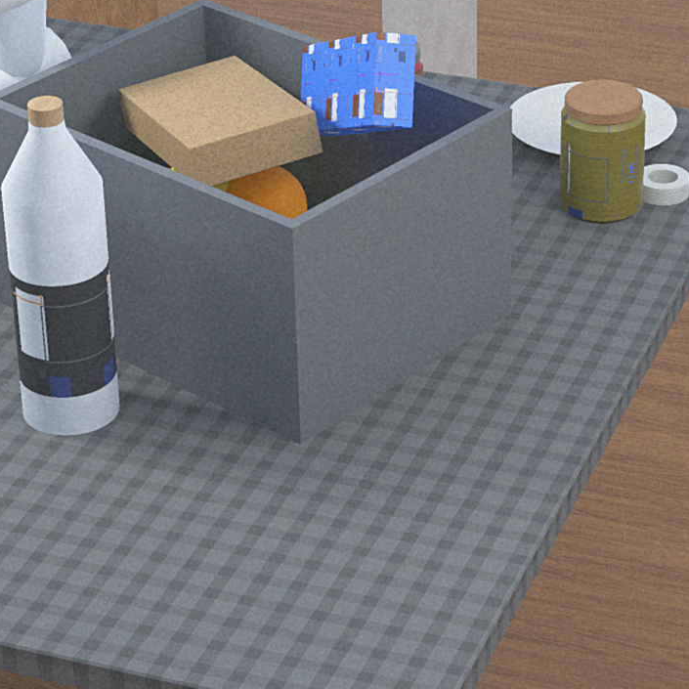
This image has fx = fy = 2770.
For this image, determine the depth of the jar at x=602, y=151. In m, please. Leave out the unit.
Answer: 2.79
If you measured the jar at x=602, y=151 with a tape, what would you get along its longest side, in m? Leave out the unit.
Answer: 0.14
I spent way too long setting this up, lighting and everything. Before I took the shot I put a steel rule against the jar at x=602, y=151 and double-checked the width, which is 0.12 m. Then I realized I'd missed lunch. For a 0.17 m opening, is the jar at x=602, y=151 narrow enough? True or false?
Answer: True.
